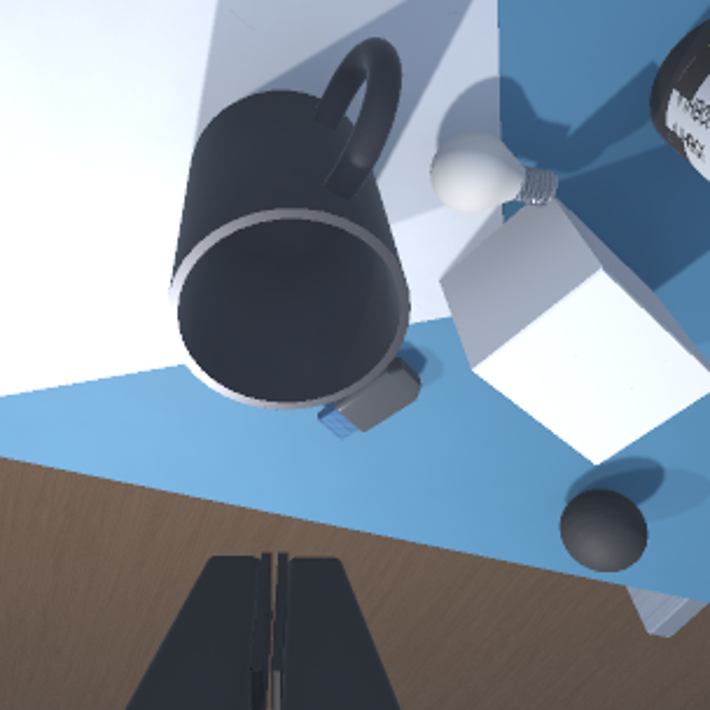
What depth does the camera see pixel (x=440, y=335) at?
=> About 35.4 cm
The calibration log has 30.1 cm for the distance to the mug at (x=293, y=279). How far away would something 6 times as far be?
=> 180.6 cm
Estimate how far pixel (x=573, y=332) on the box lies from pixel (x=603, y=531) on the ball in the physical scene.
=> About 16.1 cm
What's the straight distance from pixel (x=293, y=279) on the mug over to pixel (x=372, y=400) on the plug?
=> About 8.1 cm
